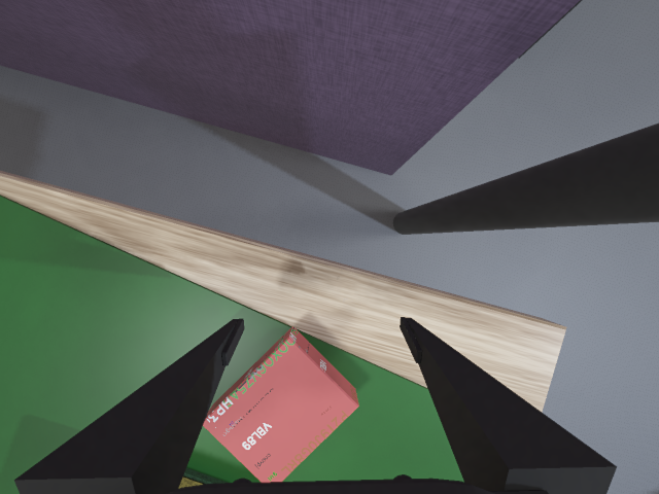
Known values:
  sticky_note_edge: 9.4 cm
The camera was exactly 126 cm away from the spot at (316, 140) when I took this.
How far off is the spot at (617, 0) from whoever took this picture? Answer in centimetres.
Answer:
148.4
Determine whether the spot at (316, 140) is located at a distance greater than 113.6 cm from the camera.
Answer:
yep
